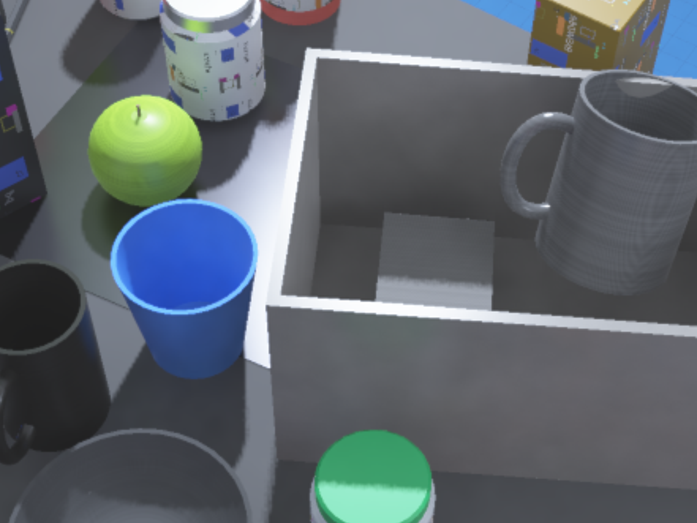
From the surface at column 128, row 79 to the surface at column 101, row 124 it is 13 cm.
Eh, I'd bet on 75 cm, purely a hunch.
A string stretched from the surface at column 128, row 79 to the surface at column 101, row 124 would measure 13 cm.
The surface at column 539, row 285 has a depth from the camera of 99 cm.
